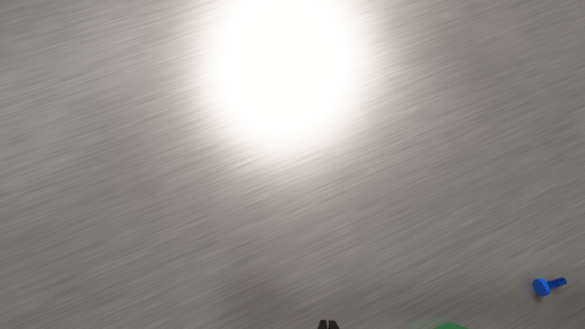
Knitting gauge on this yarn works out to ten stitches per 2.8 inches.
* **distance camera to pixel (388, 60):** 14.6 inches
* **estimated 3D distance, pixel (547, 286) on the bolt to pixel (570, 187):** 3.9 inches
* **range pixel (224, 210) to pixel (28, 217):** 5.9 inches
